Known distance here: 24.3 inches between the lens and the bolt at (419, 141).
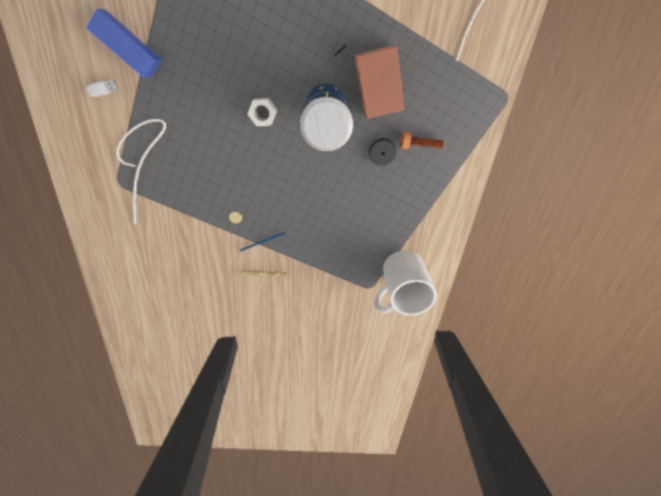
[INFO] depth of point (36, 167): 72.7 inches.
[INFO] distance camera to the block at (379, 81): 21.4 inches.
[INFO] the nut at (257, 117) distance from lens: 23.6 inches.
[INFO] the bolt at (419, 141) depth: 24.3 inches.
